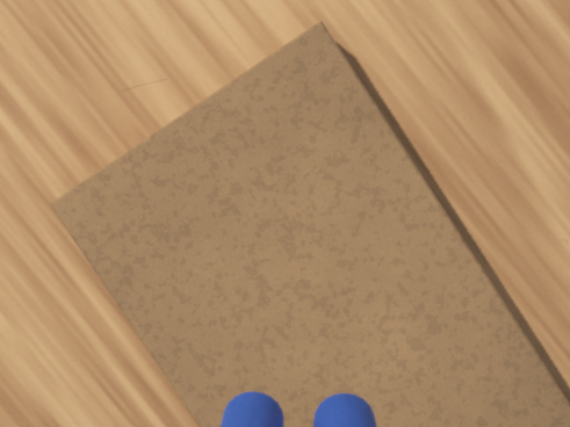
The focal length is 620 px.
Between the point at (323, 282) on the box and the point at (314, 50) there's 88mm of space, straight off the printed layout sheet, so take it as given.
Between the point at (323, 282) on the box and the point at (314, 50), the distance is 88mm.
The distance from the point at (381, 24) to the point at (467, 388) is 147mm.
